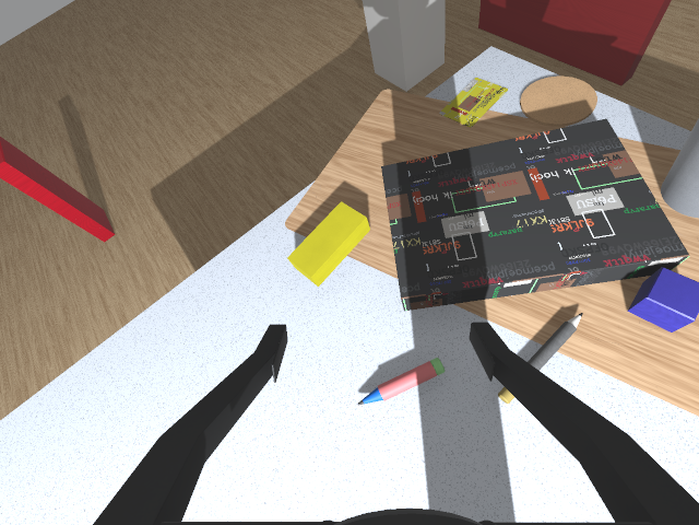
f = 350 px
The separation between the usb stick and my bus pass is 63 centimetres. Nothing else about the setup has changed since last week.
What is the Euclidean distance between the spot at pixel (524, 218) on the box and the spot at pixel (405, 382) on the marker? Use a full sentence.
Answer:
From the spot at pixel (524, 218) on the box to the spot at pixel (405, 382) on the marker it is 20.4 centimetres.
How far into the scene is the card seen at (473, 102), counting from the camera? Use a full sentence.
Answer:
The scene depth at the card seen at (473, 102) is 50 centimetres.
